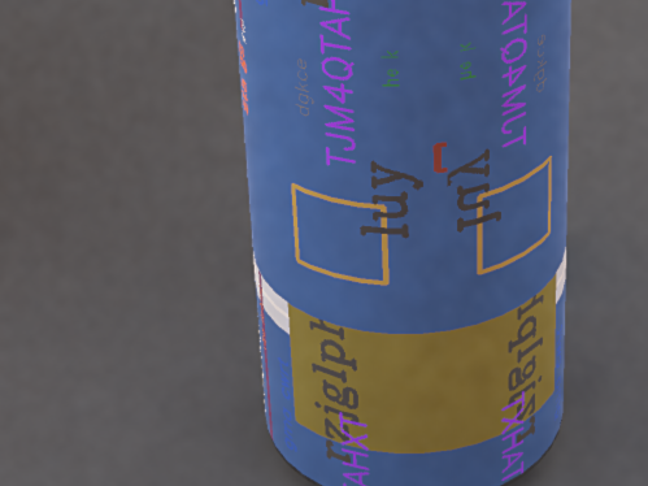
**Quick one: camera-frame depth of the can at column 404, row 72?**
32.7 cm

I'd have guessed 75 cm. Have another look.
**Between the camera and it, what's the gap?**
32.7 cm

